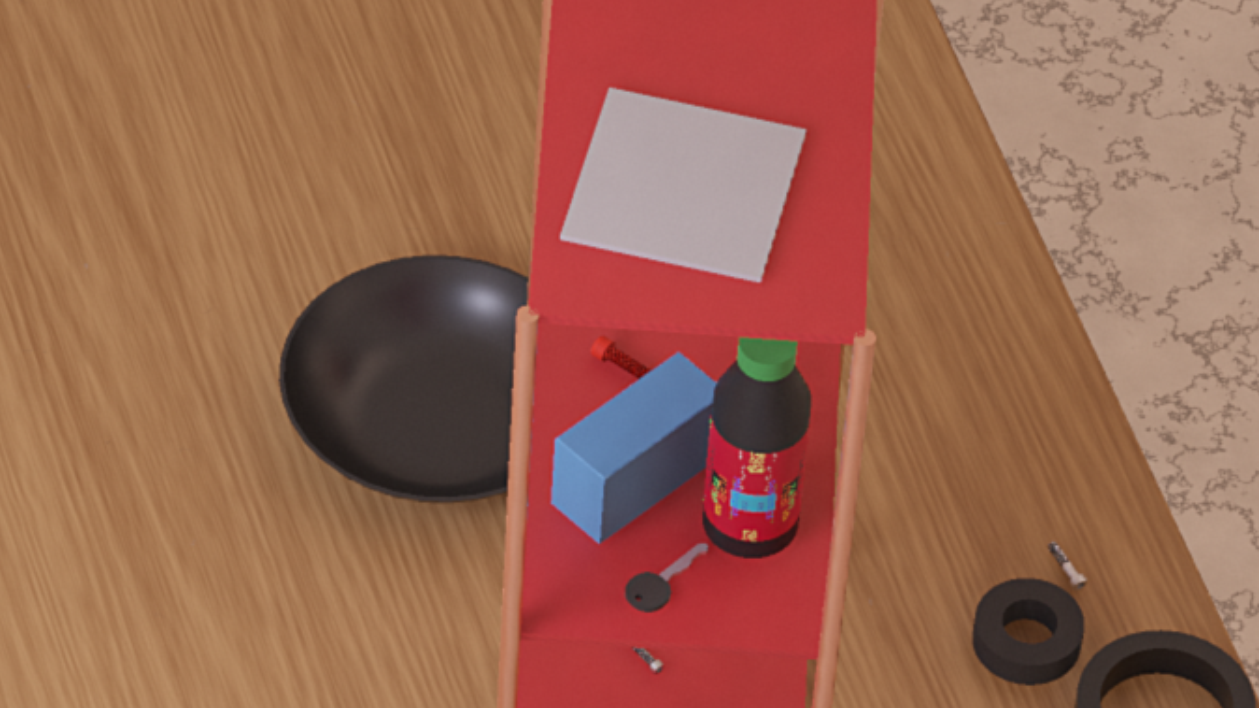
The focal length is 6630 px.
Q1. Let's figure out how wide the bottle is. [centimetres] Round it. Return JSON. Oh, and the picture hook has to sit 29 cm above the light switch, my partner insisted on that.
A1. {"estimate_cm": 5}

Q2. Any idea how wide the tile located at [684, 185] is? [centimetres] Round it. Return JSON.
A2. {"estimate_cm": 10}

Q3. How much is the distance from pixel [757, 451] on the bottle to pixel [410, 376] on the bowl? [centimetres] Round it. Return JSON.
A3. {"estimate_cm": 51}

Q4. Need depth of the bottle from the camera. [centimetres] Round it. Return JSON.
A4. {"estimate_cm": 342}

